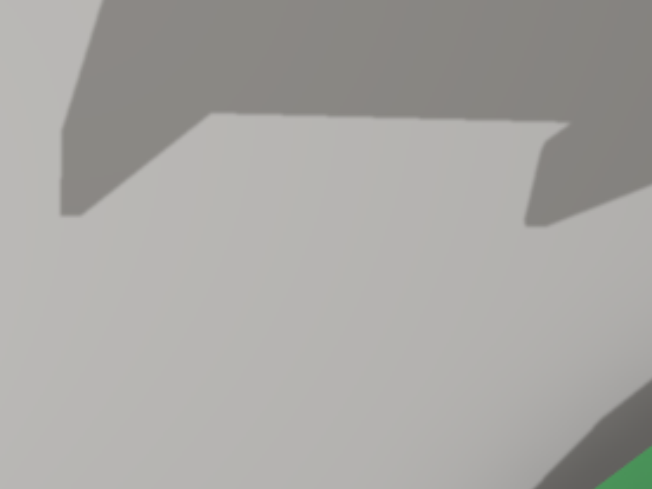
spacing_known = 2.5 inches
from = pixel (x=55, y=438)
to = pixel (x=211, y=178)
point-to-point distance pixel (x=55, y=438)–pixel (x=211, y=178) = 2.5 inches.
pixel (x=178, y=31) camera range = 6.4 inches.
